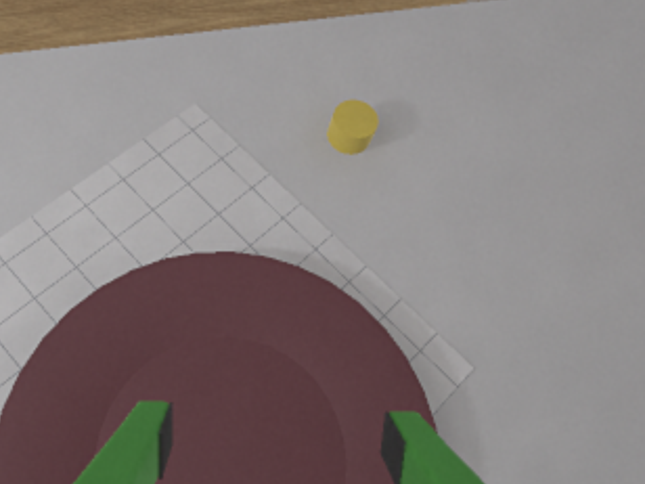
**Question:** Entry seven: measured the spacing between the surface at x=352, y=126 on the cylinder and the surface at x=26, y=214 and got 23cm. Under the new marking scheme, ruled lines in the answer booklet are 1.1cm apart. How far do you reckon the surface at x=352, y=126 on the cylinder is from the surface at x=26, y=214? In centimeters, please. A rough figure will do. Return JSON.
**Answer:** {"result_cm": 23}

